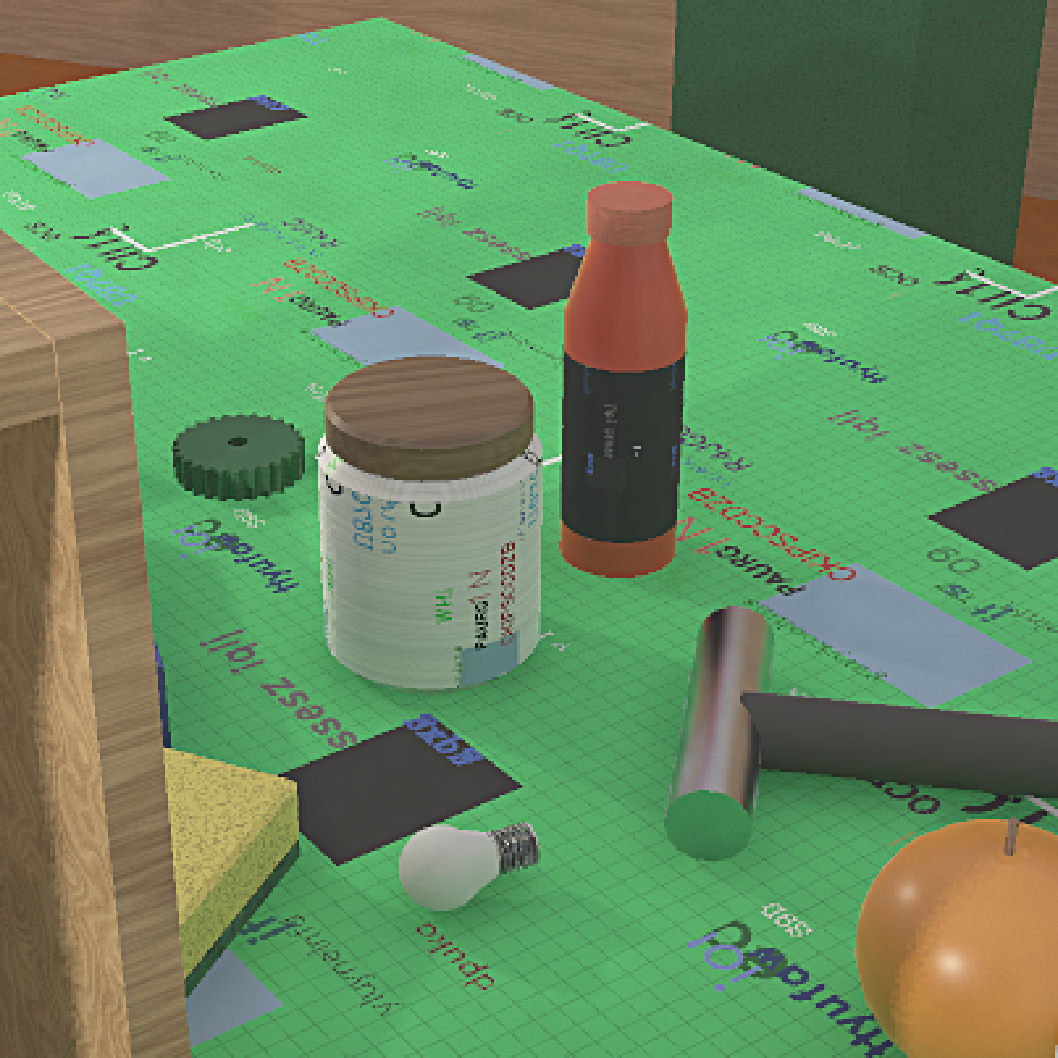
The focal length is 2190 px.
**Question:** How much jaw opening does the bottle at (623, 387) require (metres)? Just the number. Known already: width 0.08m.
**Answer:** 0.08

